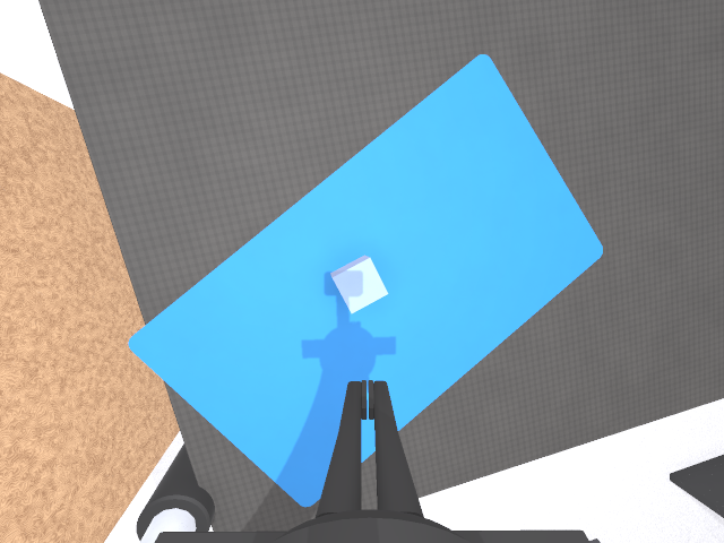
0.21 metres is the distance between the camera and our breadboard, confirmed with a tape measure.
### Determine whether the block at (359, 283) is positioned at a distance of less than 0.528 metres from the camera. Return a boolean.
True

